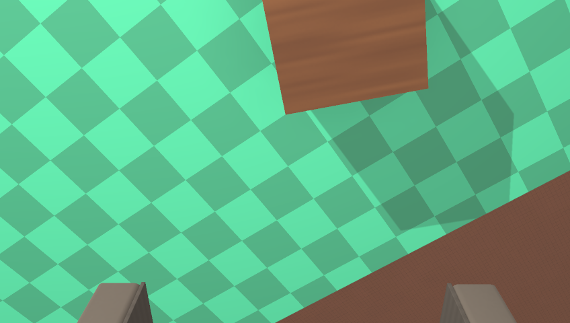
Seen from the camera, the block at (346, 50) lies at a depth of 16 cm.
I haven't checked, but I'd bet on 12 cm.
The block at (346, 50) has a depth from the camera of 16 cm.
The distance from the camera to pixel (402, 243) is 27 cm.
